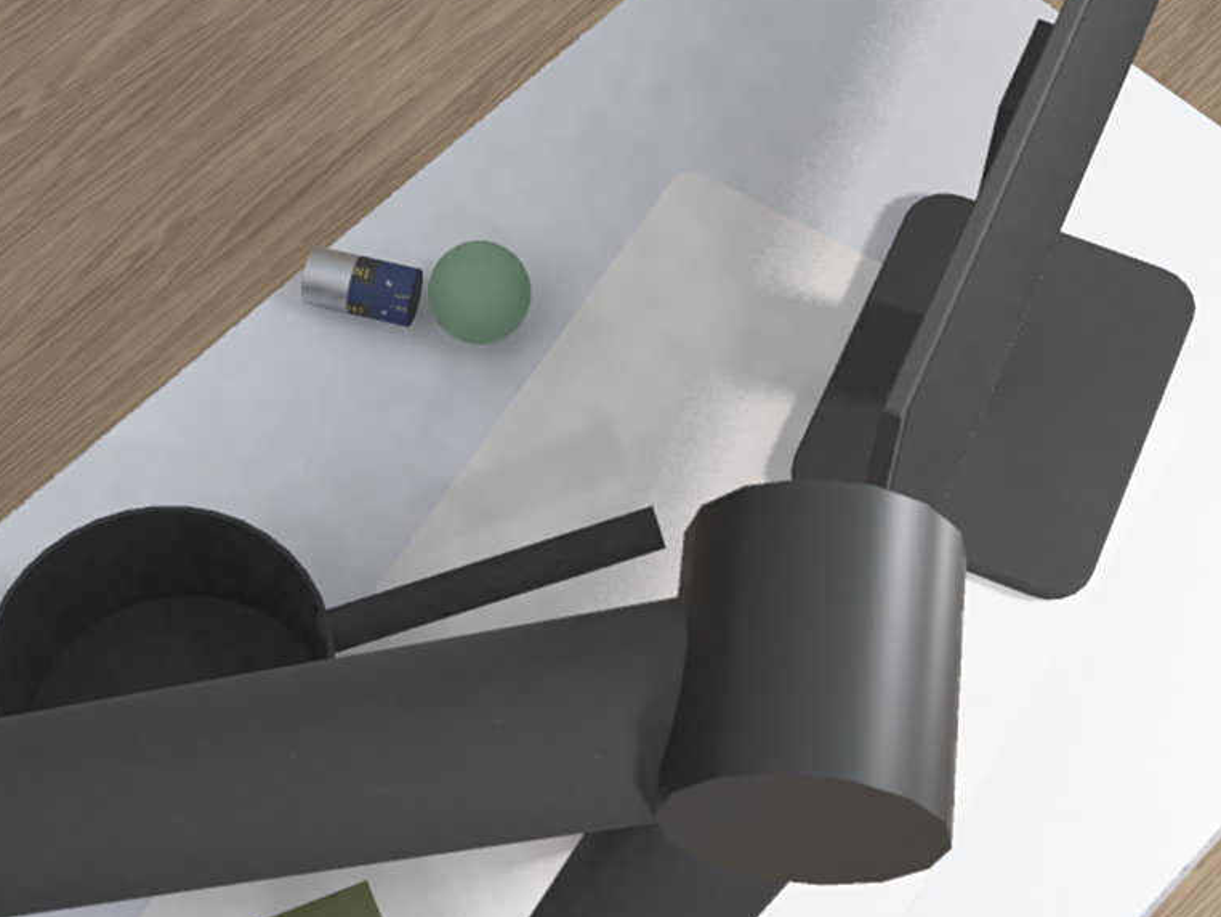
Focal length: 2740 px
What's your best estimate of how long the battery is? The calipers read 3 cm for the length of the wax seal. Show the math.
Distance ~ 149.8 cm
Opposite edges: (303, 273), (419, 298)
Size in pixels = sqrt((419 - 303)**2 + (298 - 273)**2) = 119 px
Real size = distance * size in pixels / focal length = 149.8 * 119 / 2740 = 6.5 cm
